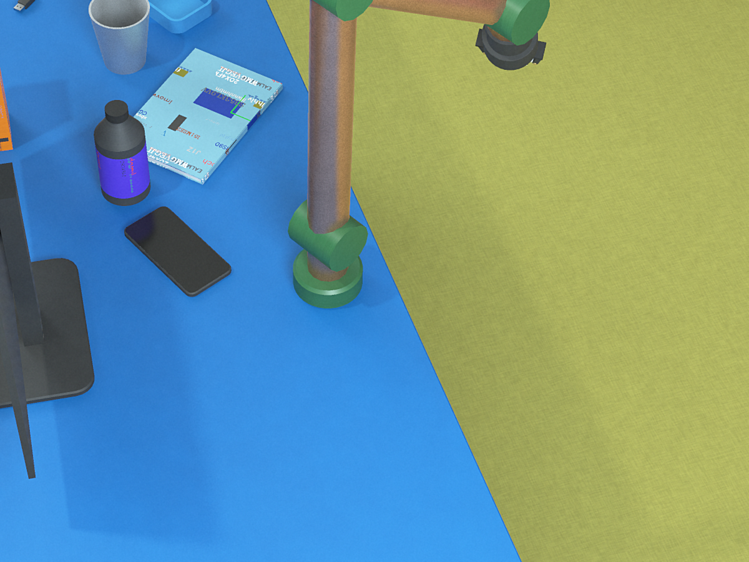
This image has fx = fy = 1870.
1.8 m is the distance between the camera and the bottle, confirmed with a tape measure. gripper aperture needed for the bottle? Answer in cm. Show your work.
Distance ≈ 180.0 cm (from the question)
Edges: (97, 156), (146, 149)
Span in pixels = sqrt((146 - 97)^2 + (156 - 149)^2) = 49 px
Real span = distance * span in pixels / focal length = 180.0 * 49 / 1870 = 4.7 cm
